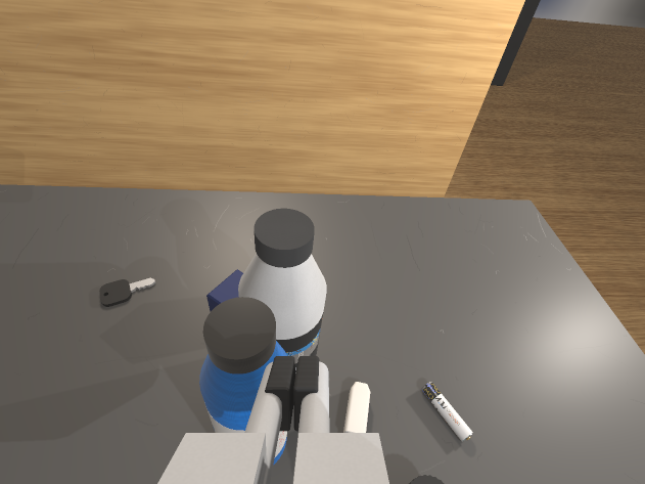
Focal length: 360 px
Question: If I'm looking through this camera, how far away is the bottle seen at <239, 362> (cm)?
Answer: 14.5 centimetres from the camera.

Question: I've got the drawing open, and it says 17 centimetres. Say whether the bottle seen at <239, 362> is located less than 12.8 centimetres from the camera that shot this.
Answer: Nope.

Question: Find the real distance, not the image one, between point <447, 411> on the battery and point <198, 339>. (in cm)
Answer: It comes to 23.9 centimetres.

